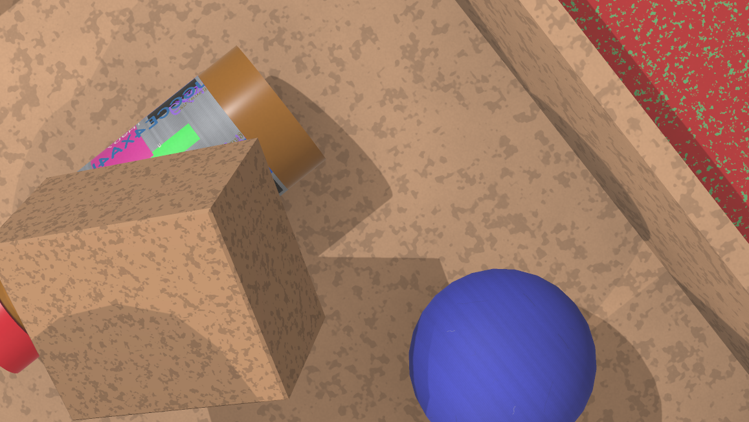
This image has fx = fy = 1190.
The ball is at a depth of 336 millimetres.
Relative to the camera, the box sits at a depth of 296 millimetres.
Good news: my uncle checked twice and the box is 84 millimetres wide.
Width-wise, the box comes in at 84 millimetres.
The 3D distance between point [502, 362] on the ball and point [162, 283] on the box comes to 111 millimetres.
